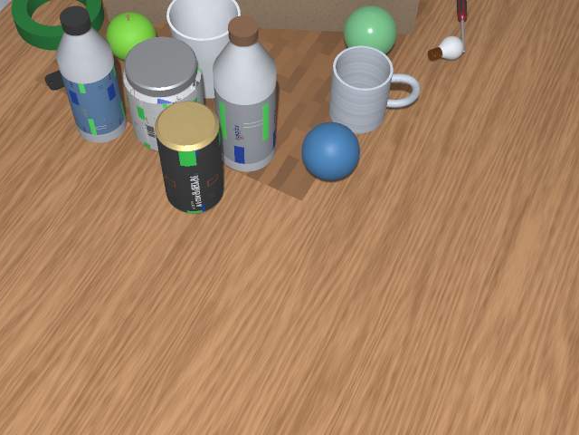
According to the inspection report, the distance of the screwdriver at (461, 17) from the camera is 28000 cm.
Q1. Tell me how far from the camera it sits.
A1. 28000 cm can't be right. It looks like about 111 cm.

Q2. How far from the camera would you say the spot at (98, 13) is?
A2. Somewhere near 107.9 cm.

